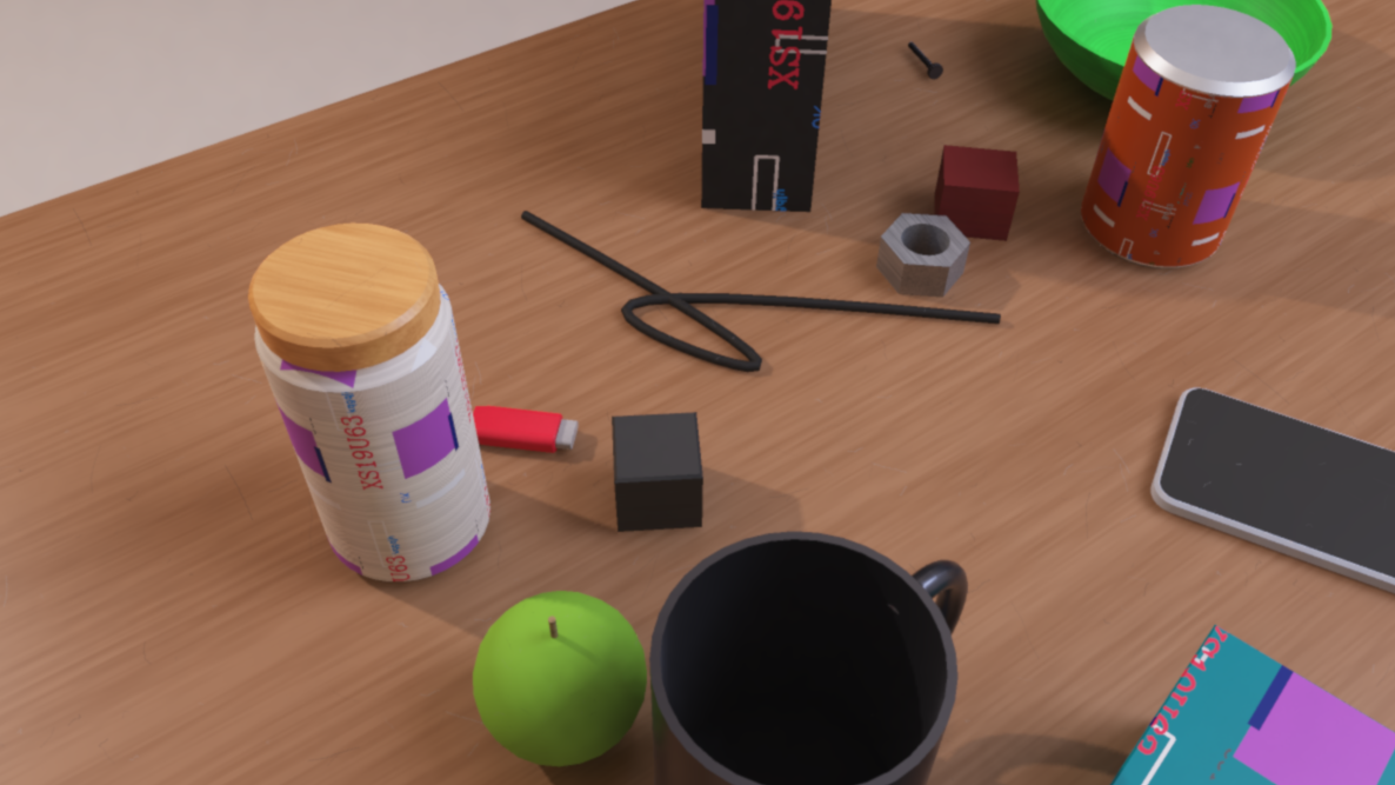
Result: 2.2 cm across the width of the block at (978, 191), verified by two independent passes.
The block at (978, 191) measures 2.2 cm across.
